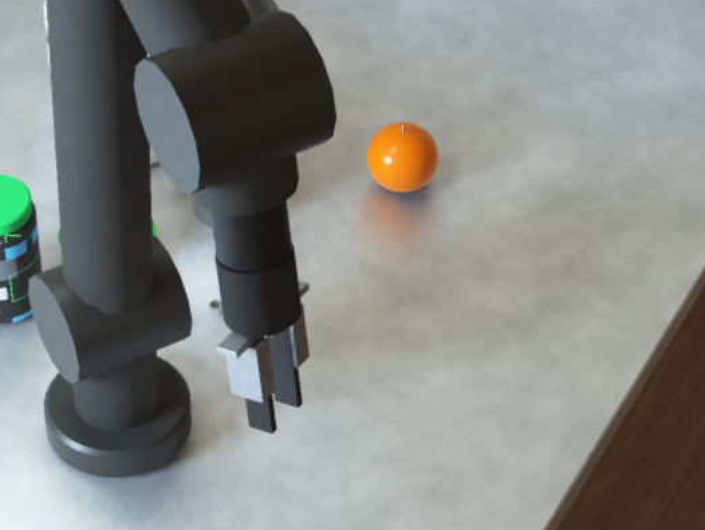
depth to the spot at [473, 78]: 9 feet.
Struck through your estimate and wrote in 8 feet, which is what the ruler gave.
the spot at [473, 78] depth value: 8 feet.
